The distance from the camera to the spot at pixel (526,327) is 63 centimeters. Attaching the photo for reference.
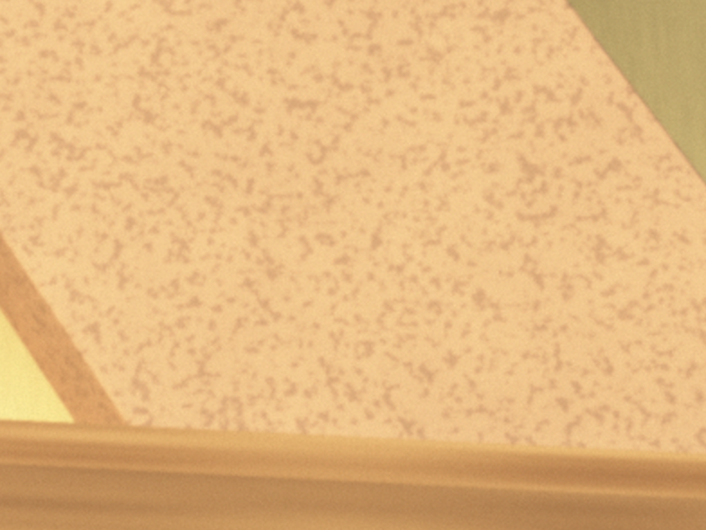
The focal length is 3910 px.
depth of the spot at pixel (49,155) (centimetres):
64
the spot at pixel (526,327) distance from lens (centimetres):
63
